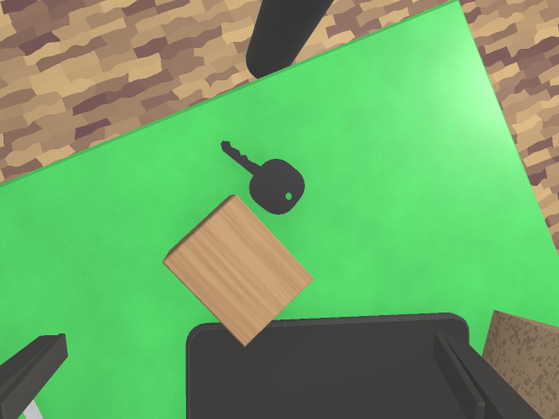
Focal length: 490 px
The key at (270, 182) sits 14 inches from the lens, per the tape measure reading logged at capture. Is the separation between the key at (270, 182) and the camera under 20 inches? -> Yes.
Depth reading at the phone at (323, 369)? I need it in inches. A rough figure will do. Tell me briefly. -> The depth is 14 inches.
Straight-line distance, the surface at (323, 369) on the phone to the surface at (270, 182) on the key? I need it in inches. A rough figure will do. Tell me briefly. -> It comes to 6 inches.
